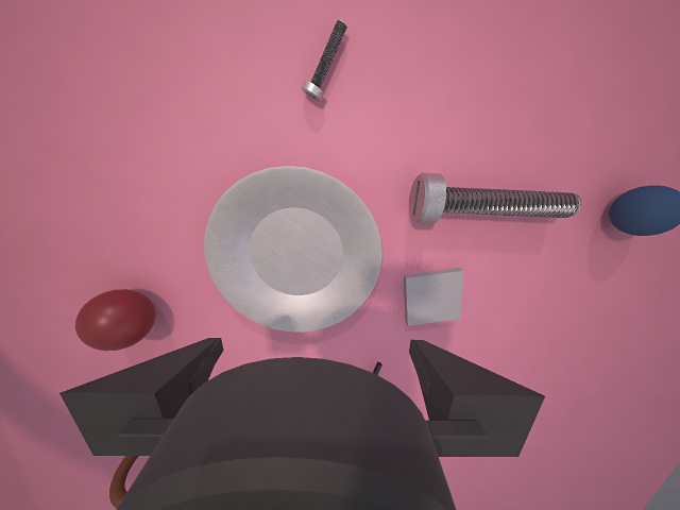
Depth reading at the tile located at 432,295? approx. 9.1 inches
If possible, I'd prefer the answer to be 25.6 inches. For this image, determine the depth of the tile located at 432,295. approx. 9.1 inches
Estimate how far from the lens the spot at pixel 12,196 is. approx. 7.7 inches
